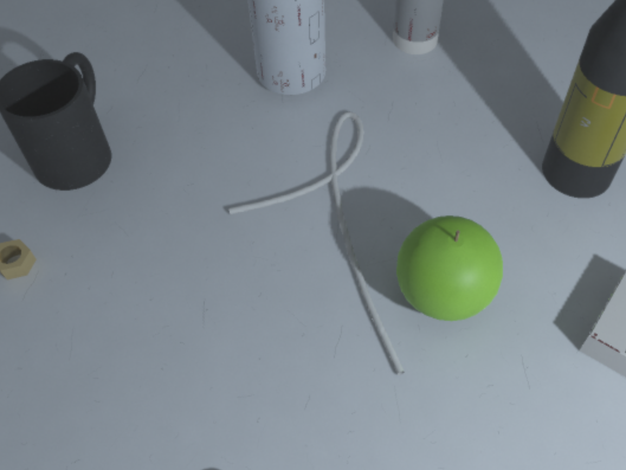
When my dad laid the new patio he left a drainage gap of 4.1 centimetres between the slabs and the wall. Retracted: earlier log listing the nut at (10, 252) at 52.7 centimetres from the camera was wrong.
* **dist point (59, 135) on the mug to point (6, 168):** 9.4 centimetres
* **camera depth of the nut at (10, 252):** 55.9 centimetres
